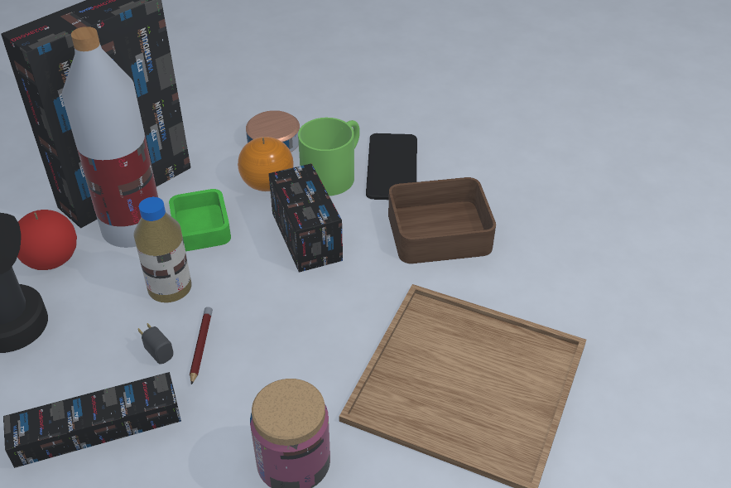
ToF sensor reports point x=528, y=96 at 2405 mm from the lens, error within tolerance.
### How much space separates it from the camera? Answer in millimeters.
2405

